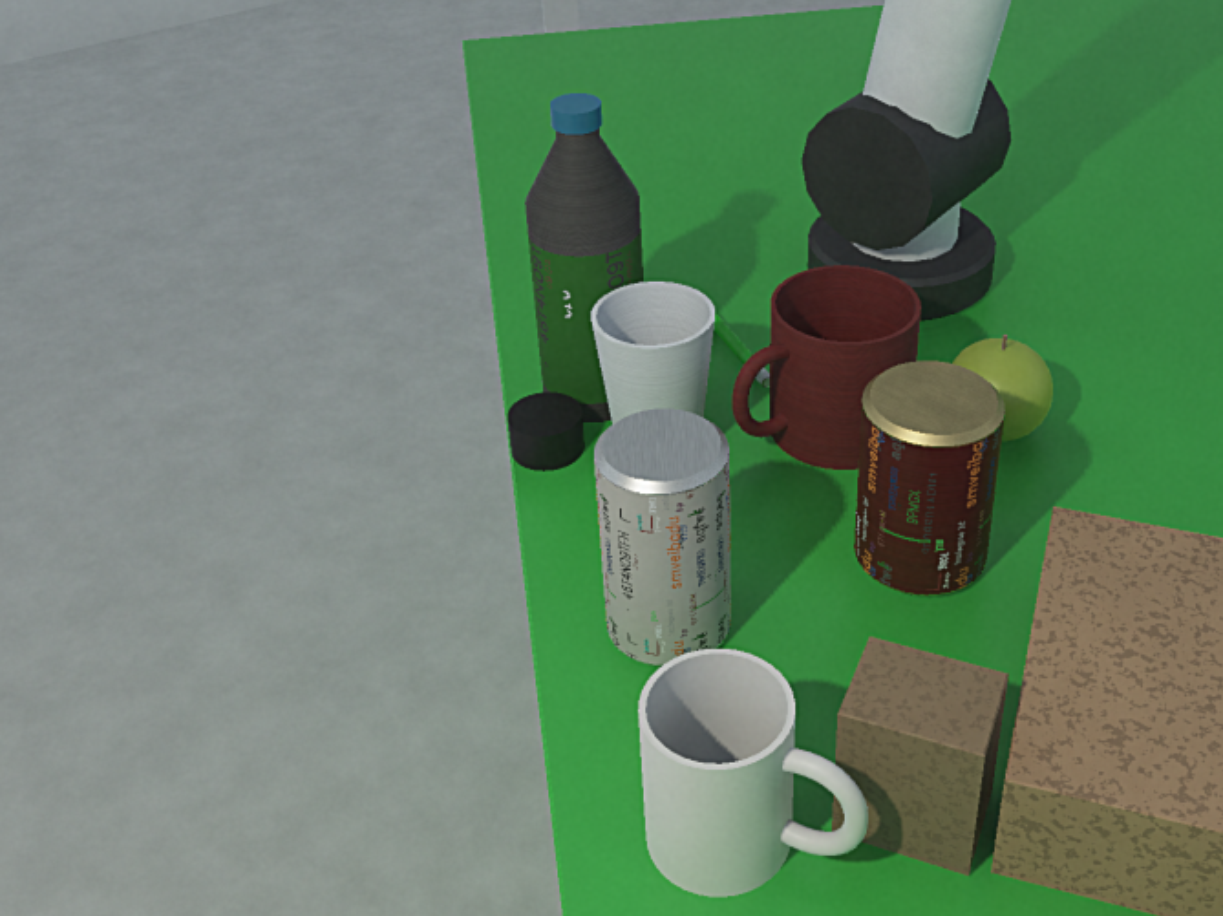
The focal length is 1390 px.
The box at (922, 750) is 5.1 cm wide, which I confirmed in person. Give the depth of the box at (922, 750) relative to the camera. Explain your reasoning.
Physical size = 5.1 cm, as given
Edges: (838, 734), (993, 776)
Apparent size = √((993 - 838)² + (776 - 734)²) = 161 px
Depth = focal length × physical size / apparent size = 1390 × 5.1 / 161 = 44.0 cm
